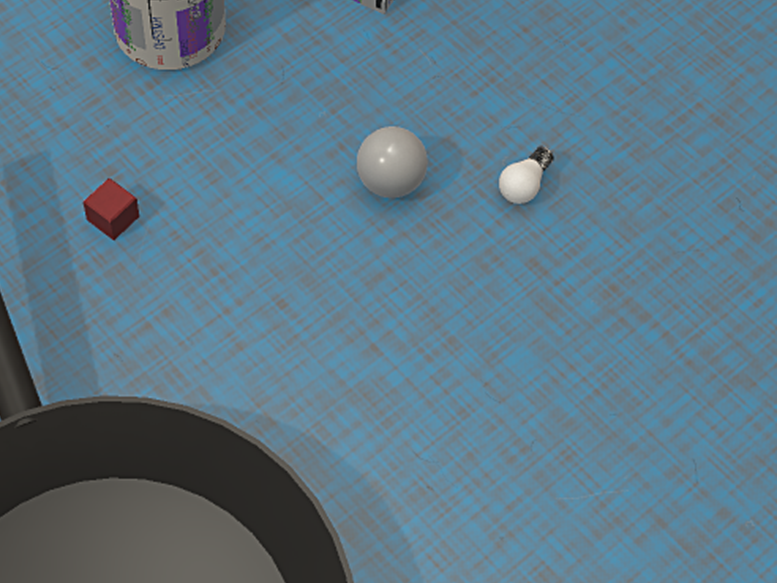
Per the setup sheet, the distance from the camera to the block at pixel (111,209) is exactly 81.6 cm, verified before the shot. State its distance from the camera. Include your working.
Depth = 81.6 cm (given)
There's nothing to calculate: the depth is 81.6 cm.
